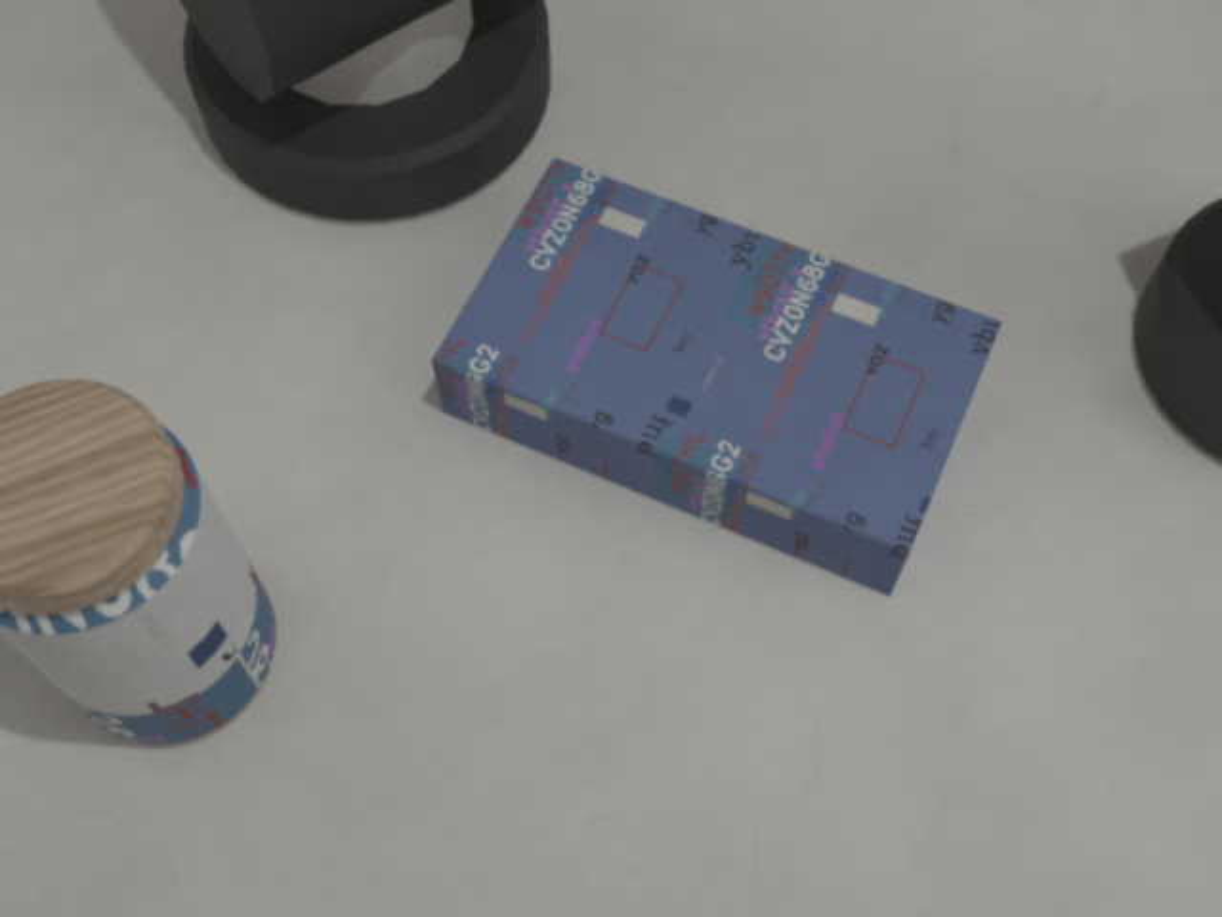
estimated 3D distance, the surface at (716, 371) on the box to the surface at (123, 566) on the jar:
0.204 m.
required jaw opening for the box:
0.099 m.
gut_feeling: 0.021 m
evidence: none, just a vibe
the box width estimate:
0.099 m.
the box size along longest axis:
0.166 m.
